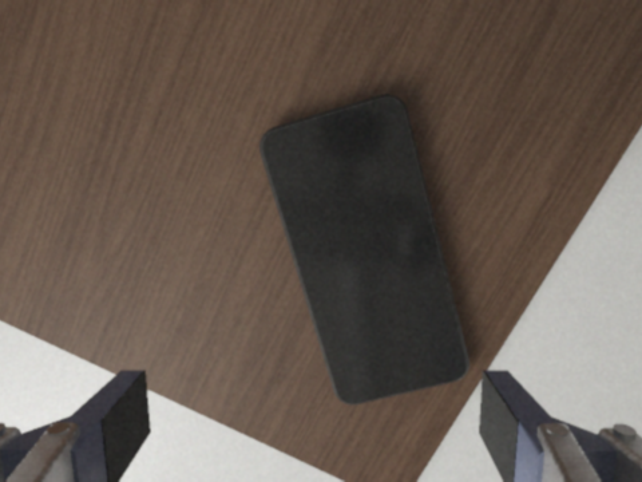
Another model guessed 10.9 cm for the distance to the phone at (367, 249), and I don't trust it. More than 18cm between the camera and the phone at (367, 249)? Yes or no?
Yes
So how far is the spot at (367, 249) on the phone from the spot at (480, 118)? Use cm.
Roughly 8cm
